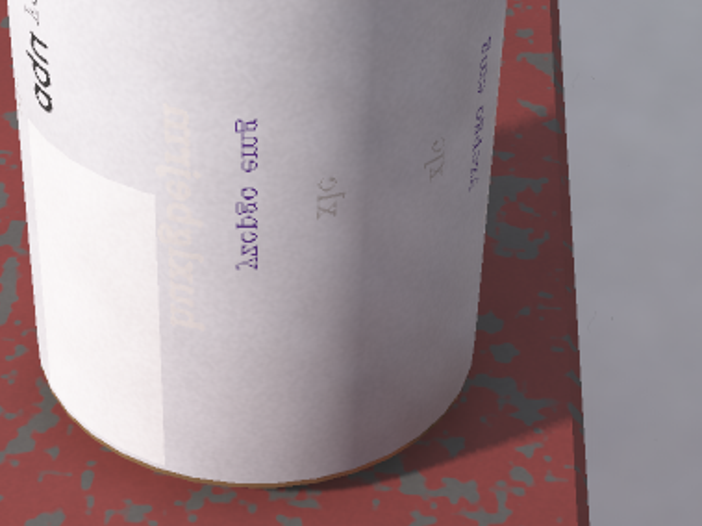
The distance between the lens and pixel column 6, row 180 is 334mm.
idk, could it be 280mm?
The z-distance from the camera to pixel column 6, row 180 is 334mm.
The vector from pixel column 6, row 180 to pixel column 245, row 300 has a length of 95mm.
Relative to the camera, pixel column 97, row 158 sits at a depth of 246mm.
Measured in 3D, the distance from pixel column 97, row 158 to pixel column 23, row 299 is 70mm.
